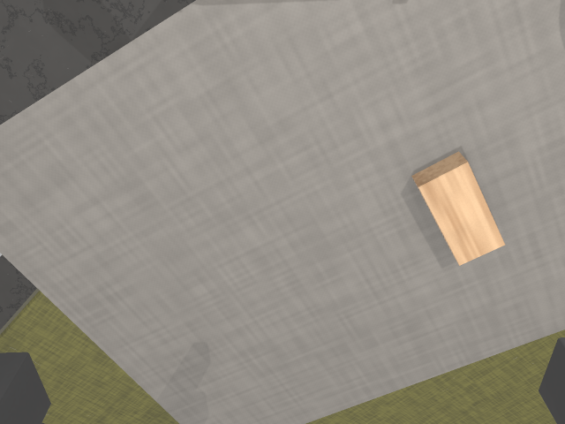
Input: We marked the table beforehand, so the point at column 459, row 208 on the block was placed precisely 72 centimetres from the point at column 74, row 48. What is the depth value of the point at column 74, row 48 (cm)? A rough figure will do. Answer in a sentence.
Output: The point at column 74, row 48 sits 75 centimetres from the camera.
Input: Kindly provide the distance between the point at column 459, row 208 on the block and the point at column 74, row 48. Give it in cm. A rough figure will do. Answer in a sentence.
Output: A string stretched from the point at column 459, row 208 on the block to the point at column 74, row 48 would measure 72 centimetres.
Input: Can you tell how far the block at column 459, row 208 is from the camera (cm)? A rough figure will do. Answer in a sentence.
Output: Relative to the camera, the block at column 459, row 208 sits at a depth of 23 centimetres.
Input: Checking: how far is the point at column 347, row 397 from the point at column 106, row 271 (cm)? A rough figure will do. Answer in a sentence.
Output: From the point at column 347, row 397 to the point at column 106, row 271 it is 18 centimetres.
